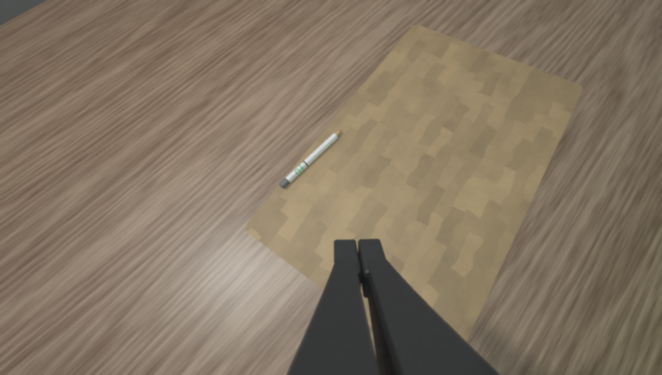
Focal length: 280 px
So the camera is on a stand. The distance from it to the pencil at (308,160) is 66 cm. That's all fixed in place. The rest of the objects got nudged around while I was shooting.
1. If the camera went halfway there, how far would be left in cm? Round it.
33
